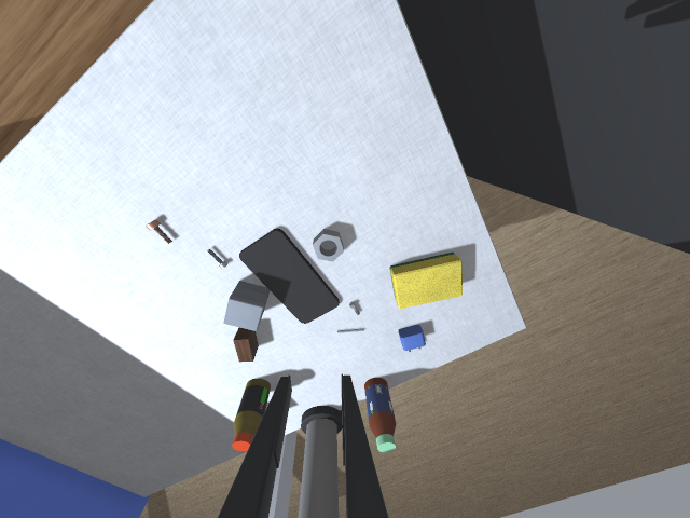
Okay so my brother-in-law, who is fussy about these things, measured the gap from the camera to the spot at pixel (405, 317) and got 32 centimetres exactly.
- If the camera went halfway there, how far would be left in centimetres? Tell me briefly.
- Going by the figure you gave, it's 16 centimetres.
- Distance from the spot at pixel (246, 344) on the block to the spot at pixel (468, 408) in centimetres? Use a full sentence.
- A straight line from the spot at pixel (246, 344) on the block to the spot at pixel (468, 408) would be 170 centimetres long.
